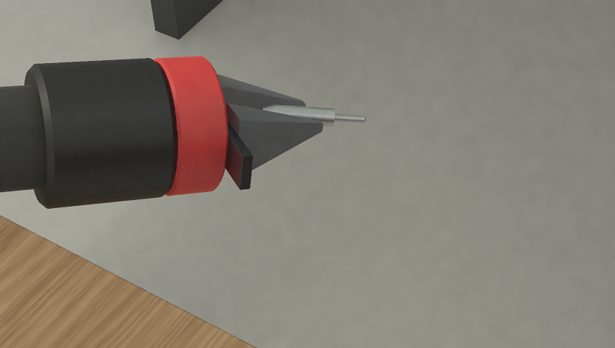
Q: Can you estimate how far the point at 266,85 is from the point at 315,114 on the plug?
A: Roughly 198.4 centimeters
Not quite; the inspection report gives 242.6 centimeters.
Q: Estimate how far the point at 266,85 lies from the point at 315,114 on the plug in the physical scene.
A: 242.6 centimeters
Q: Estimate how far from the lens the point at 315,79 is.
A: Roughly 314.7 centimeters
